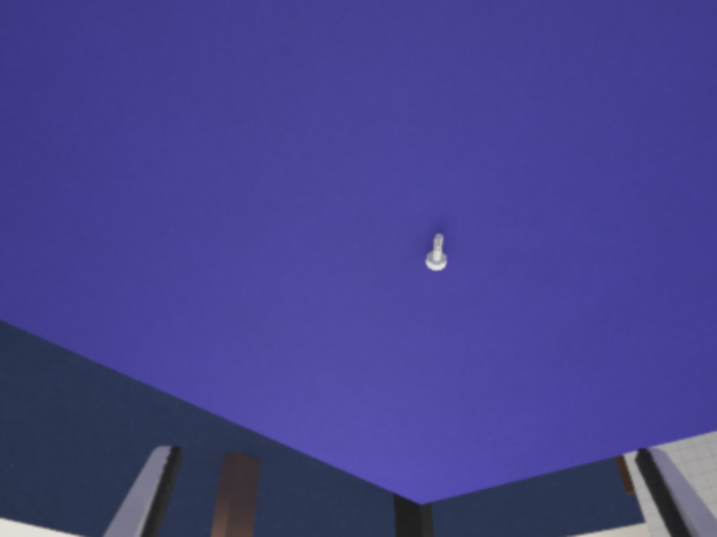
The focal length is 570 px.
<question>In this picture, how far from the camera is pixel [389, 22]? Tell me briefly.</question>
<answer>Looks like 23.4 cm.</answer>
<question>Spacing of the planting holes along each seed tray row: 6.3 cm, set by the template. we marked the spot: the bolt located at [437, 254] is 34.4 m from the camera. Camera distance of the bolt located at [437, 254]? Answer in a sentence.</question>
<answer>Roughly 34.4 cm. The 34.4 m figure must have the wrong number or unit.</answer>
